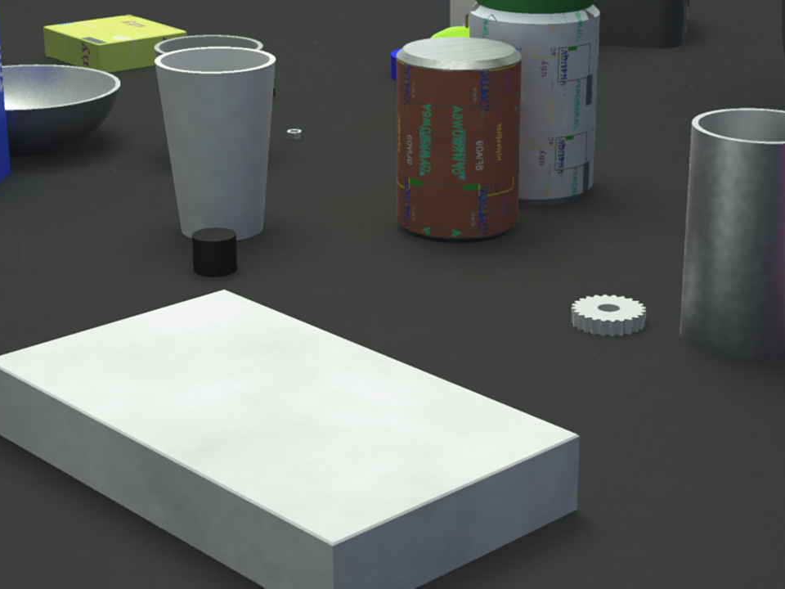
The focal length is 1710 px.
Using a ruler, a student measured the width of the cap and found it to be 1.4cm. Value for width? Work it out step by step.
Physical size ≈ 1.4 cm (your figure)
No estimate is needed, so the answer is 1.4 cm.
